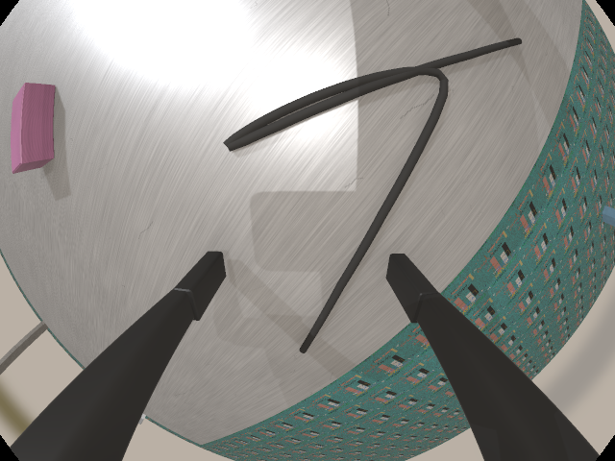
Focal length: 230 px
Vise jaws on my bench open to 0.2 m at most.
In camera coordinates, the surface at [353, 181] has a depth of 0.102 m.
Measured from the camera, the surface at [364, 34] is 0.079 m away.
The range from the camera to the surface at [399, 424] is 1.75 m.
